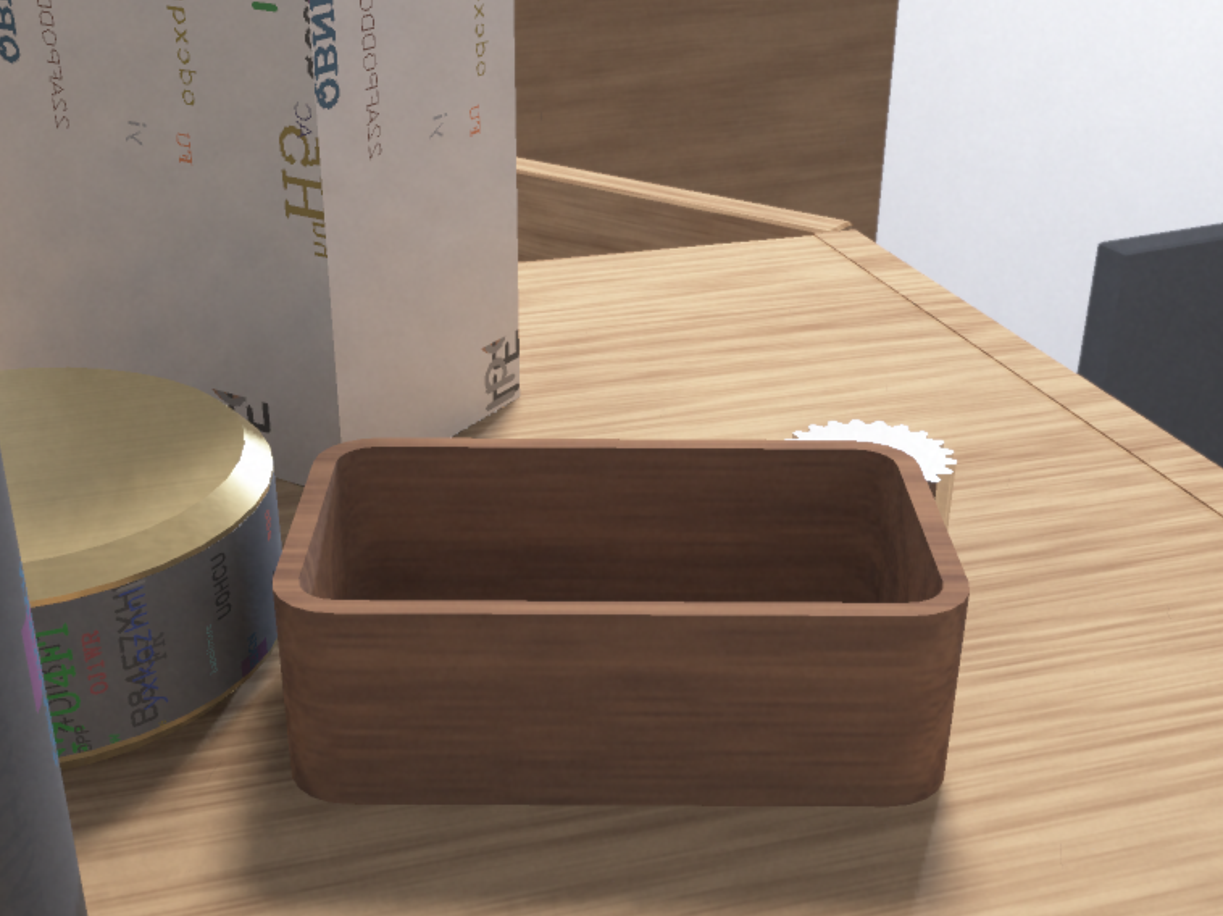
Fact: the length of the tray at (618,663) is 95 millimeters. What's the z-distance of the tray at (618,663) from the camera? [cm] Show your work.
Physical size ≈ 9.5 cm (your figure)
Edge pixels: (276, 620), (963, 624)
Apparent size = √((963 - 276)² + (624 - 620)²) = 687 px
Focal length ≈ 1650 px
Distance = focal length · physical size / apparent size = 1650 · 9.5 / 687 = 22.8 cm
